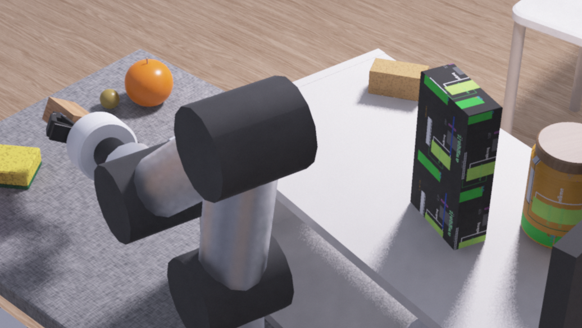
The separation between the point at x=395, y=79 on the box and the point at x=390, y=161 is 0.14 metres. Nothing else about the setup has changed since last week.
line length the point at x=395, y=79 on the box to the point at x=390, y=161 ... 0.14 metres
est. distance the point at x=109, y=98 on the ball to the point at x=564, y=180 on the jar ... 0.86 metres
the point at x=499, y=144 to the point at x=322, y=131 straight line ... 0.21 metres
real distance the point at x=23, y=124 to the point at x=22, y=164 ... 0.15 metres
